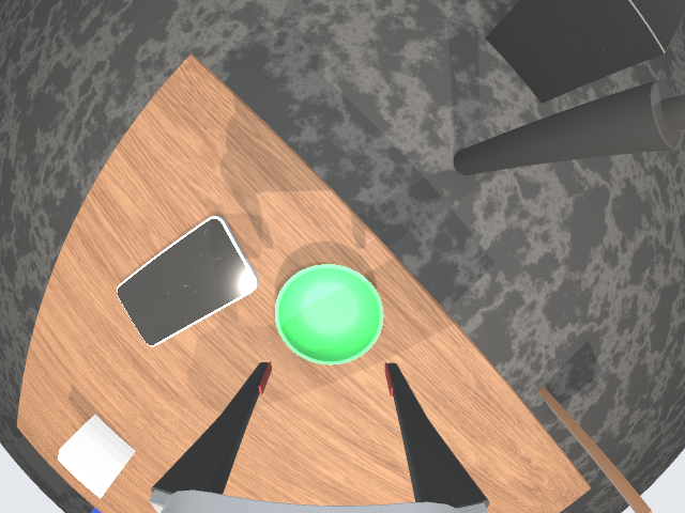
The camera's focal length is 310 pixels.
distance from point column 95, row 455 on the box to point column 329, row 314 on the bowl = 38.2 cm.
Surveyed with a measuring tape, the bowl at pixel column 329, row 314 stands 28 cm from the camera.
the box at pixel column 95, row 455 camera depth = 27.4 cm.
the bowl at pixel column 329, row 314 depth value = 28 cm.
